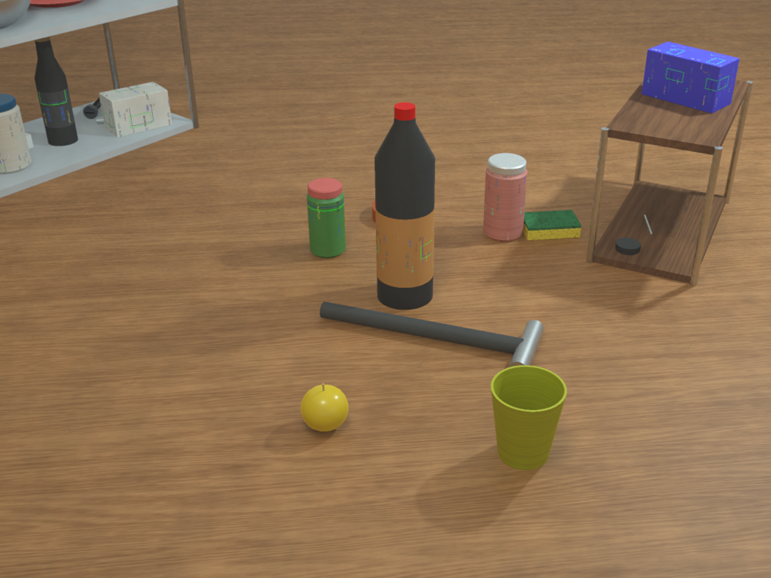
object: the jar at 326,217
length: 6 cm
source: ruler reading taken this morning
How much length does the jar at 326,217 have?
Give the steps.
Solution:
Physical size: about 6.0 cm (as stated)
Answer: 6.0 cm
